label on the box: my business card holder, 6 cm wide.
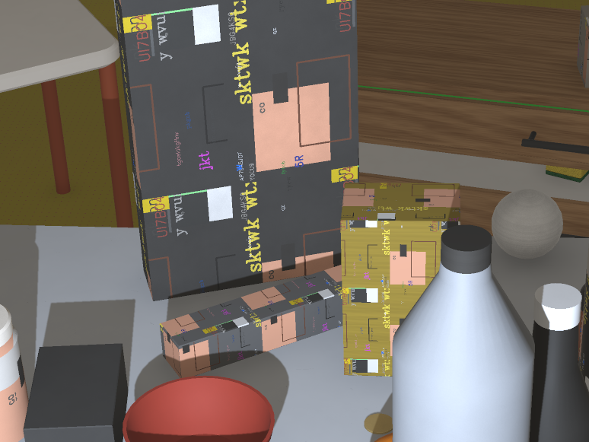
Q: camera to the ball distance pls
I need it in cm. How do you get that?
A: Actual span: about 6.5 cm
Opposite edges: (494, 213), (560, 235)
Apparent span = sqrt((560 - 494)^2 + (235 - 213)^2) = 70 px
Focal length: about 1490 px
Distance = focal length * actual span / apparent span = 1490 * 6.5 / 70 = 138.4 cm
